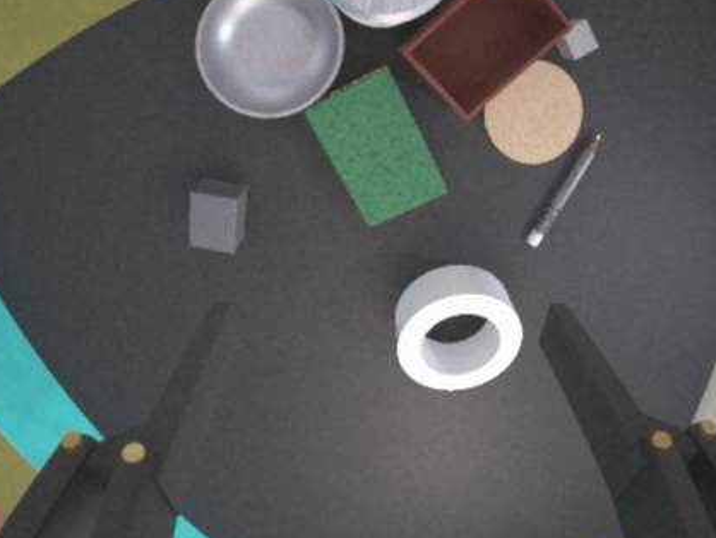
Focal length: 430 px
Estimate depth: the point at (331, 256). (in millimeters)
388 mm
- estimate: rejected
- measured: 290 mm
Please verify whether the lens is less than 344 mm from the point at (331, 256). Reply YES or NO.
YES
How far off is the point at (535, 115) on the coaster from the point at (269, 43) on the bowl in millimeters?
163 mm
